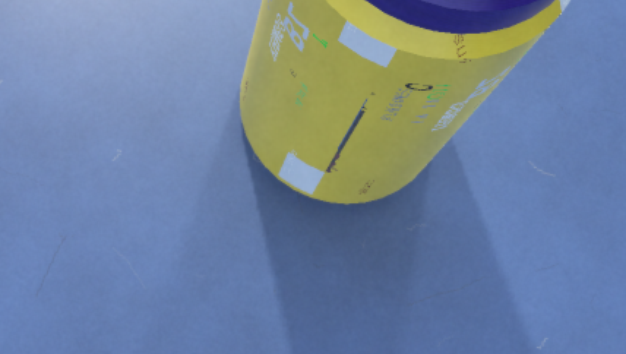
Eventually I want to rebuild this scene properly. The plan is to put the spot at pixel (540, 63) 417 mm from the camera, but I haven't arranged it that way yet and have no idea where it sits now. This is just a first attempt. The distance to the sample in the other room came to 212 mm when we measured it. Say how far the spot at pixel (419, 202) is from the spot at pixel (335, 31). roughly 127 mm
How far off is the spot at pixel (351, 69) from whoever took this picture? The camera is 240 mm from the spot at pixel (351, 69).
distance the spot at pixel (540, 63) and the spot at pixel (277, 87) Looks like 125 mm.
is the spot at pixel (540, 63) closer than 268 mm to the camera No
